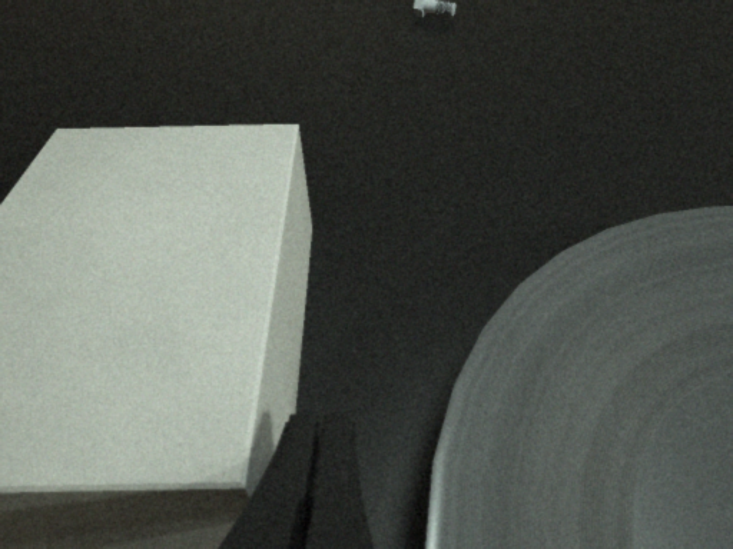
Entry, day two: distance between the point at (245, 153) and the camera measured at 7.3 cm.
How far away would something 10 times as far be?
It works out to 73 cm.
